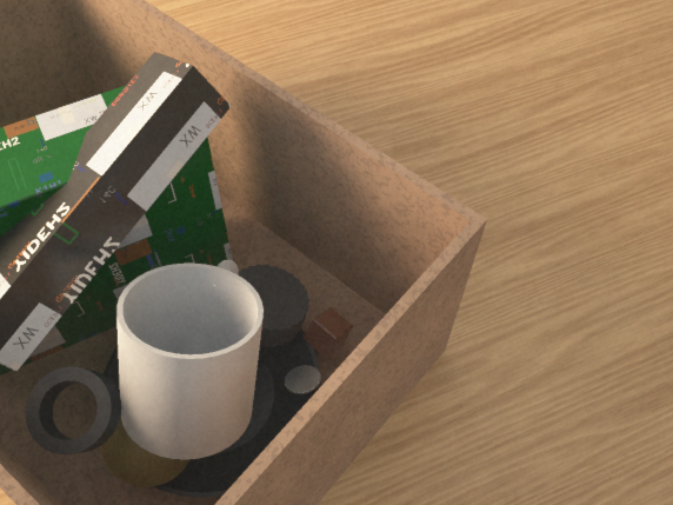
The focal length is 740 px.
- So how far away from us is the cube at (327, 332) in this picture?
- Depth: 51 centimetres.
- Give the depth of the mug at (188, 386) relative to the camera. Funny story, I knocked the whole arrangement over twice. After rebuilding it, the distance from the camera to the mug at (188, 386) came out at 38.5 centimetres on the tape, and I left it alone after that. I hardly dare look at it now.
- Based on your figure, 38.5 centimetres.
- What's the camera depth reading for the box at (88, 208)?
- 40.3 centimetres.
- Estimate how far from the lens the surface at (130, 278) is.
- Depth: 51.5 centimetres.
